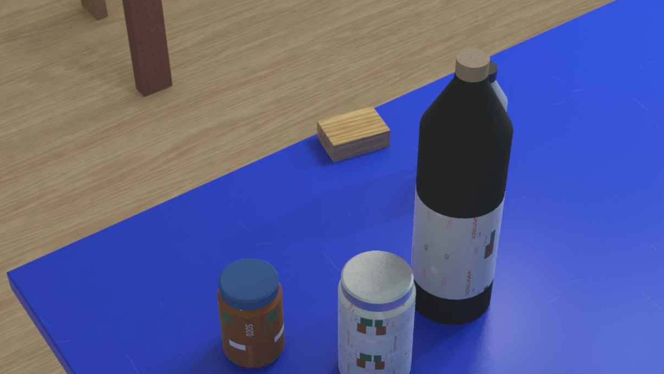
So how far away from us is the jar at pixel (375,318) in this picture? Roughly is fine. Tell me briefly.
The depth of the jar at pixel (375,318) is 100 cm.
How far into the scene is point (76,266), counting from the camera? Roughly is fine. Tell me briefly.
Point (76,266) sits 121 cm from the camera.
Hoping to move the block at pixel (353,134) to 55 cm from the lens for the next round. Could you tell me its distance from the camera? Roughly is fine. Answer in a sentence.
The scene depth at the block at pixel (353,134) is 134 cm.
